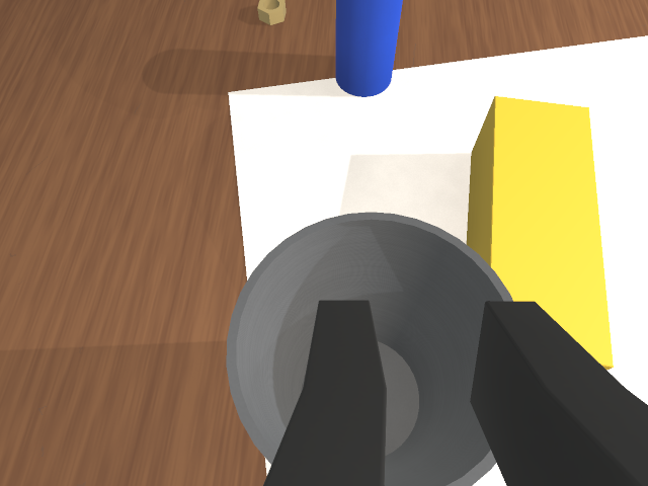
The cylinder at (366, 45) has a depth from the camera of 285 millimeters.
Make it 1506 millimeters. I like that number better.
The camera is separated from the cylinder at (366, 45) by 285 millimeters.
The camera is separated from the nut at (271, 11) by 351 millimeters.
